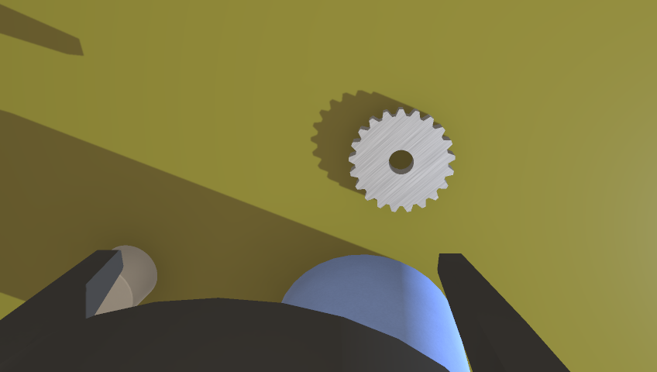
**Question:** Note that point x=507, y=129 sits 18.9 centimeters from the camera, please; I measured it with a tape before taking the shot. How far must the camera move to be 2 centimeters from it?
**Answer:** That would be 16.9 centimeters.

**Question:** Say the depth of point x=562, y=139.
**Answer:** That's 18.8 centimeters.

